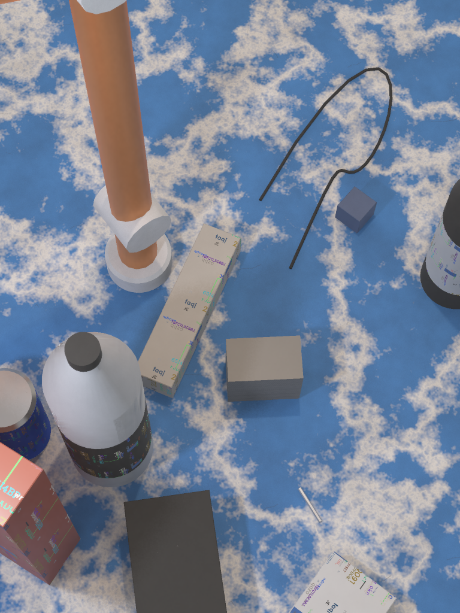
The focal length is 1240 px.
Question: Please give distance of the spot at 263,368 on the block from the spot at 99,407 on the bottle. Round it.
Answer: about 10 inches

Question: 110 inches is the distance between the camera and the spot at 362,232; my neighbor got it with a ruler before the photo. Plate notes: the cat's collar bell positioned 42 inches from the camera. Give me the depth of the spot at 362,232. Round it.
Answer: 110 inches

